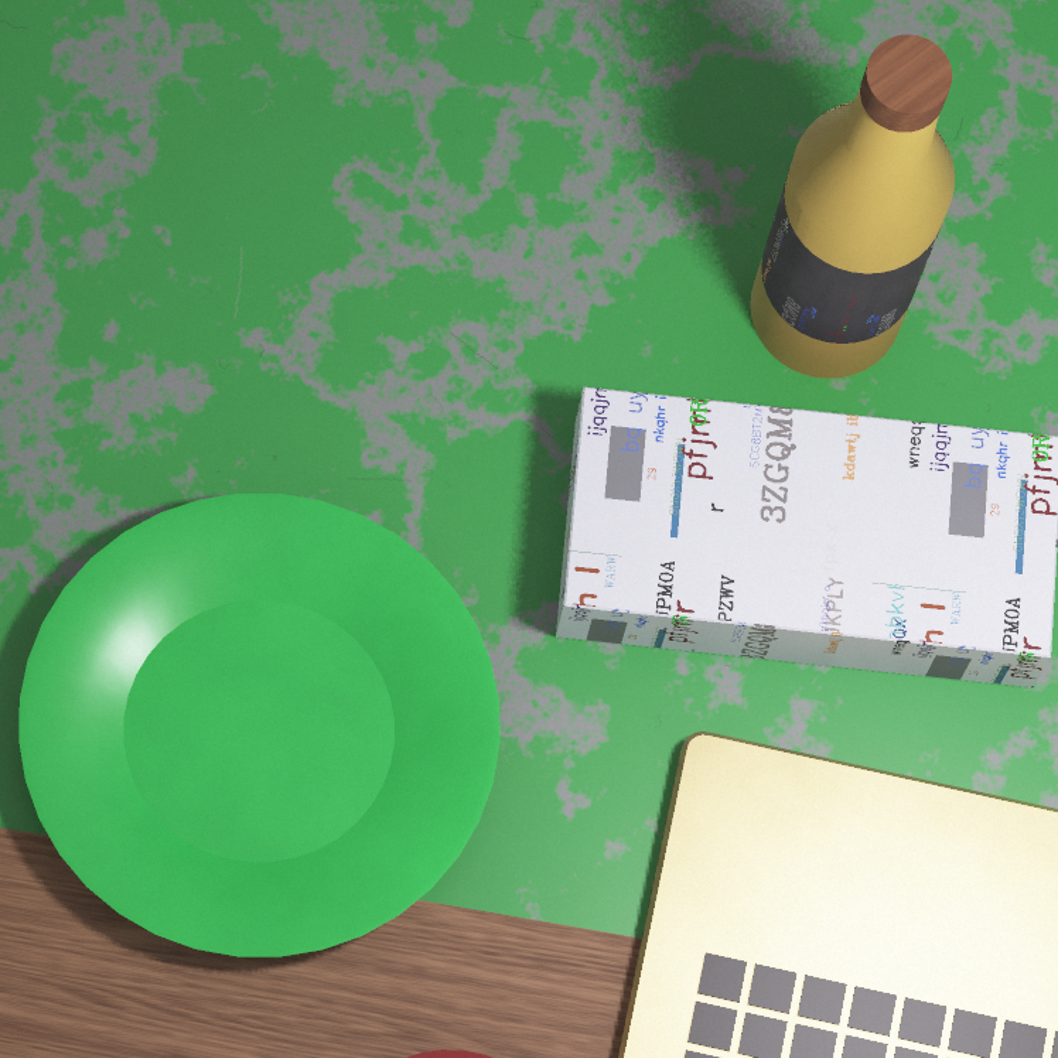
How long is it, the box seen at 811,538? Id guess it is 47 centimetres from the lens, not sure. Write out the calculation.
Depth ~ 180.1 cm
Endpoints: (567, 511), (1055, 562)
Apparent size = sqrt((1055 - 567)**2 + (562 - 511)**2) = 491 px
Focal length ~ 4750 px
True size = depth * apparent size / focal length = 180.1 * 491 / 4750 = 18.6 cm
